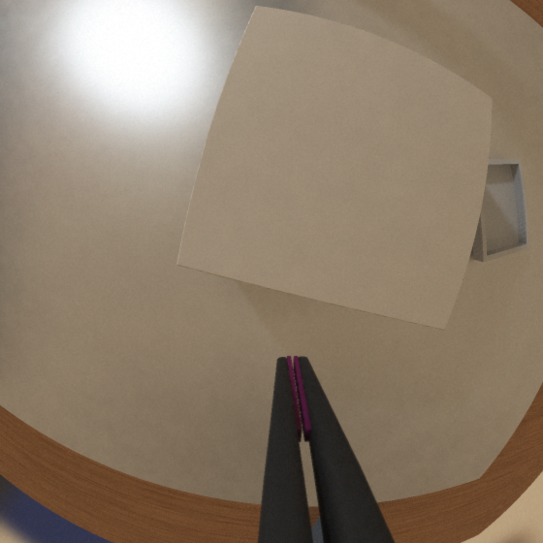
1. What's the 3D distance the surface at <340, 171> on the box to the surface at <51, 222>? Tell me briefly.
Somewhere around 0.33 meters.
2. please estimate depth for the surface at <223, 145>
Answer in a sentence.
It's about 0.14 meters away.
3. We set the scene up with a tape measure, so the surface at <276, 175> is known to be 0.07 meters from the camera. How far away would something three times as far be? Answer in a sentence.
Going by the figure you gave, it's 0.21 meters.
